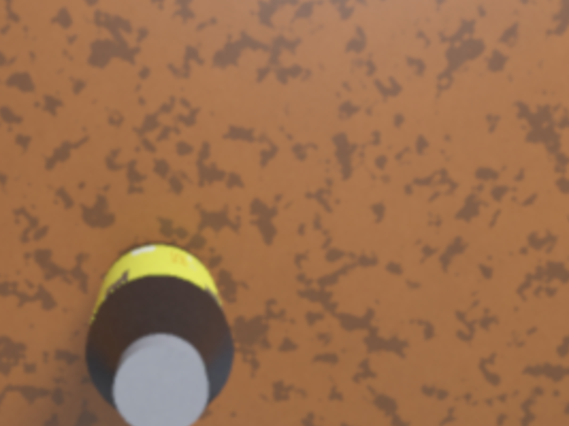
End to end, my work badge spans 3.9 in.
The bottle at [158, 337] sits 9.9 in from the camera.
